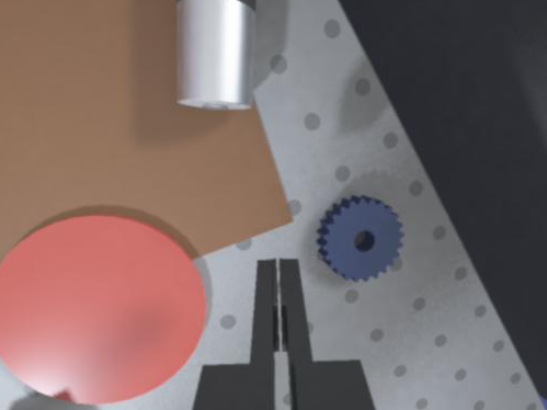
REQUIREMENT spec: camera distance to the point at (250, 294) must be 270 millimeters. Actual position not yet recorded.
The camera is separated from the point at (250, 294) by 192 millimeters.
